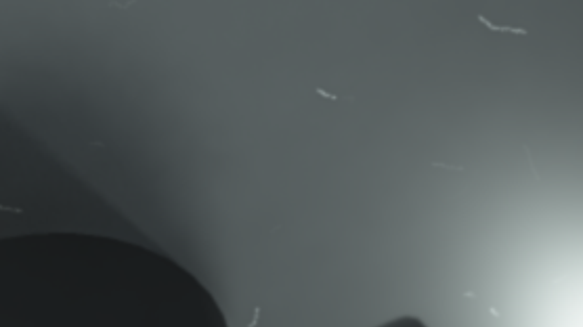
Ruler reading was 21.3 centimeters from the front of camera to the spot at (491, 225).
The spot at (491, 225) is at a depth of 21.3 centimeters.
